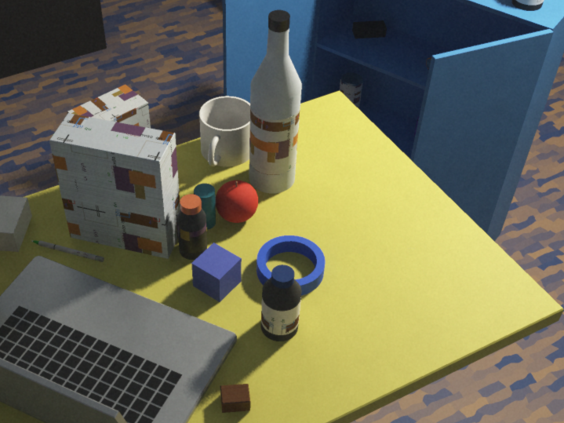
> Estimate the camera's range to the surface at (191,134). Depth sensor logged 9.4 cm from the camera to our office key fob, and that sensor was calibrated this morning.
287.1 cm.
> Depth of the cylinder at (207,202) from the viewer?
About 121.9 cm from the camera.
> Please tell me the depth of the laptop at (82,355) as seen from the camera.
Its depth is about 106.4 cm.
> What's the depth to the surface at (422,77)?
Maybe 220.8 cm.
